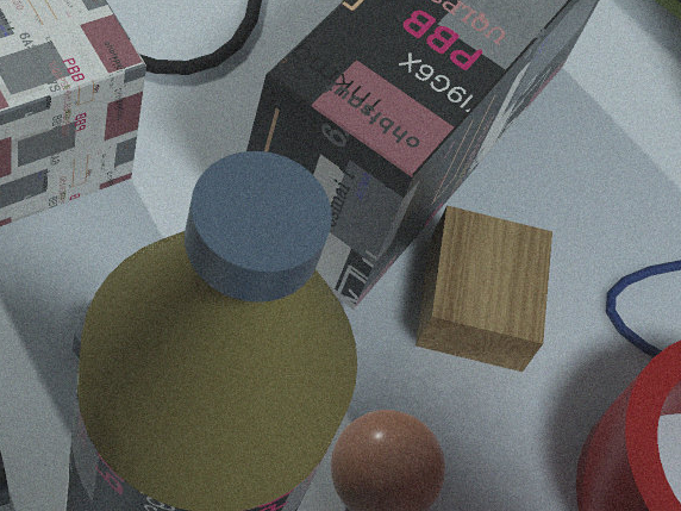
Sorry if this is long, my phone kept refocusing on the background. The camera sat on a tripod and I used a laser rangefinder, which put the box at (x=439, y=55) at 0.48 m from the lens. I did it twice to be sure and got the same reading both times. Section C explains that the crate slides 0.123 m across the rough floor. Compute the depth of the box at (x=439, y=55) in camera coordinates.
0.48 m
